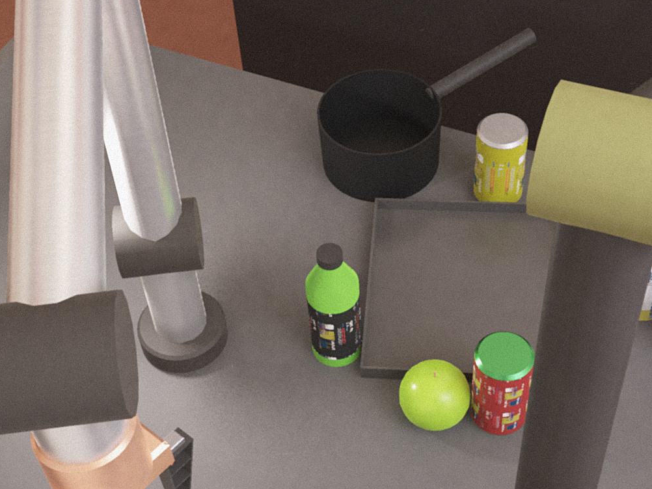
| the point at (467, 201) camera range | 1.56 meters |
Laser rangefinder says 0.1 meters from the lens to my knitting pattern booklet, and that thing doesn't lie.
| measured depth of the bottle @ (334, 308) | 1.34 meters |
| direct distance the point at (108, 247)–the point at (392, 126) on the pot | 0.44 meters |
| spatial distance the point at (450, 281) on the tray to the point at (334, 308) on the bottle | 0.22 meters |
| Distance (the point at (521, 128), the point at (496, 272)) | 0.19 meters |
